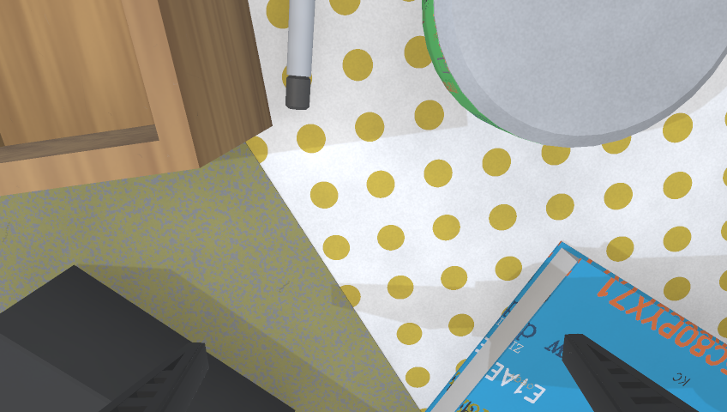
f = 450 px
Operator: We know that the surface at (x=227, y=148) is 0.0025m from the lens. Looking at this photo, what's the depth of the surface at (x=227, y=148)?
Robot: It looks closer to 0.109m, so I'd double-check that 0.0025m.
